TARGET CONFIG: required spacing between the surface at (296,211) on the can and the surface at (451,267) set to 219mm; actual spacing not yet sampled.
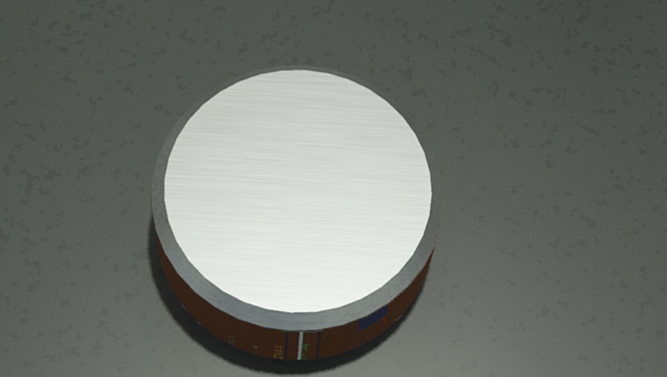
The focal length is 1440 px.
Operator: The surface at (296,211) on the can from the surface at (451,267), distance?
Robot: About 60mm.
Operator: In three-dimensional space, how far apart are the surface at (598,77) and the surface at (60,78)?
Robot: About 176mm.
